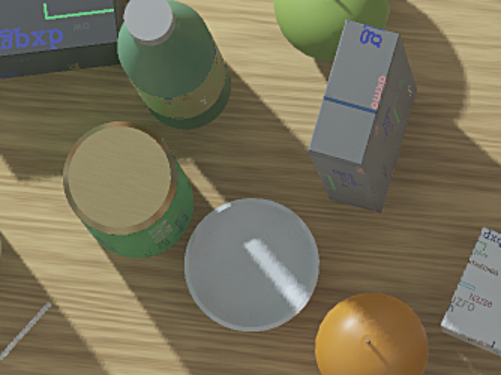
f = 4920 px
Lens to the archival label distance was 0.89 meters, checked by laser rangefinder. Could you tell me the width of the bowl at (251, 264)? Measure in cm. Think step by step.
Distance ≈ 325.7 cm
Edge pixels: (185, 264), (318, 264)
Span in the image = 318 - 185 = 133 px
True span = distance · span in the image / focal length = 325.7 · 133 / 4920 = 8.8 cm
